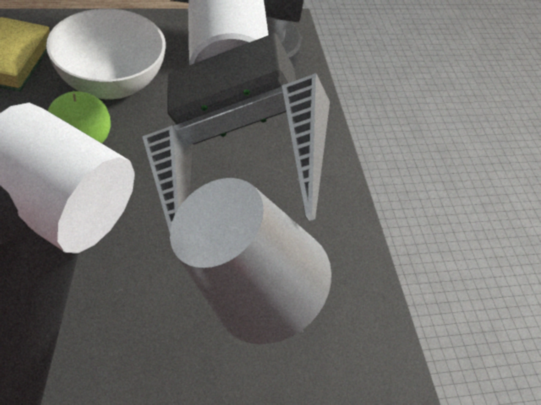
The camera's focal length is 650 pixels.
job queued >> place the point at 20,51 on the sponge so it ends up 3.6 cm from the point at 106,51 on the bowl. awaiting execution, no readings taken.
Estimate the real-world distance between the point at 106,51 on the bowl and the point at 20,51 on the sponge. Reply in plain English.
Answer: Estimated: 10.3 cm.
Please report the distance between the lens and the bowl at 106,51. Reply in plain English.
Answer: About 82.3 cm from the camera.
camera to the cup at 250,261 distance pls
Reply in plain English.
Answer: About 36.6 cm.
